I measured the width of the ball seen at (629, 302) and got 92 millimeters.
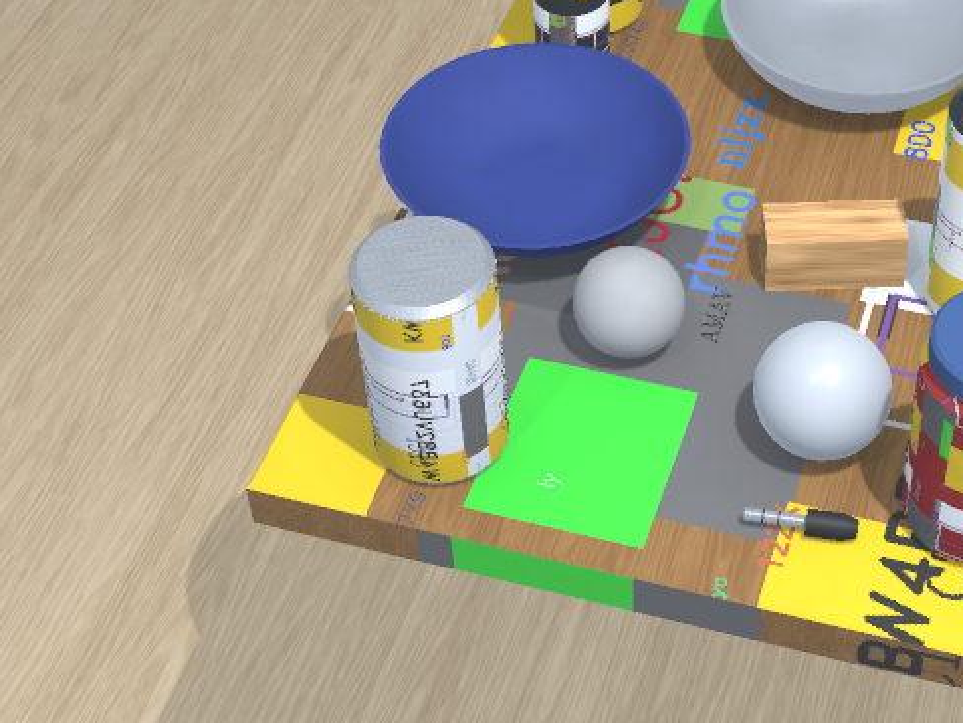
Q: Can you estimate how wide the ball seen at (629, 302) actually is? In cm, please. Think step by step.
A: Real size = 9.2 cm (given)
There's nothing to calculate: the width is 9.2 cm.
